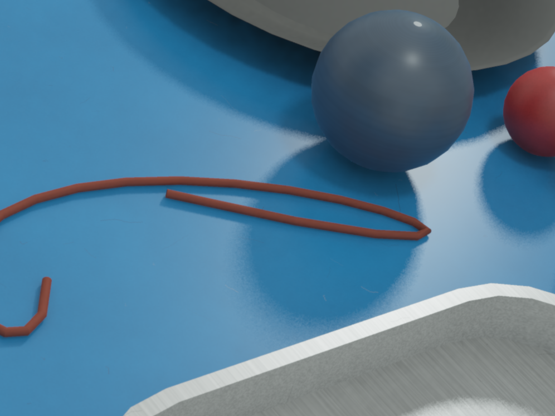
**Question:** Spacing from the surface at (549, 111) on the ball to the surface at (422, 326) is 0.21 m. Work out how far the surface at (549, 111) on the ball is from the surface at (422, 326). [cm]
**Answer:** 21 centimetres

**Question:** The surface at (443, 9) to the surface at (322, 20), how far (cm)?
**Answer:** 9.7 centimetres

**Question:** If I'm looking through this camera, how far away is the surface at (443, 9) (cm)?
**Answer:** 106.2 centimetres

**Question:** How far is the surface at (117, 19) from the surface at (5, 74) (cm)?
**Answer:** 9.9 centimetres

